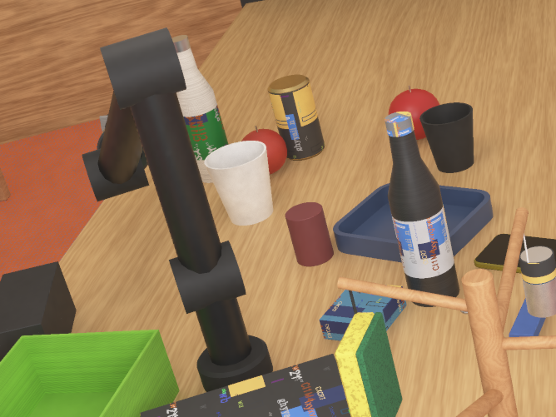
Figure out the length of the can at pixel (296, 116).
Approximately 0.132 m.
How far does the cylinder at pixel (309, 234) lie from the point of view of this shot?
Its depth is about 1.493 m.
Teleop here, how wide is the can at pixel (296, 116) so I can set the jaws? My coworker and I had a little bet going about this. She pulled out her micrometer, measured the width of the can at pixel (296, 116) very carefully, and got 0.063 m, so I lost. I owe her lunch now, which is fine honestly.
According to the information above, 0.063 m.
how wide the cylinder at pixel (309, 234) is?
0.047 m wide.
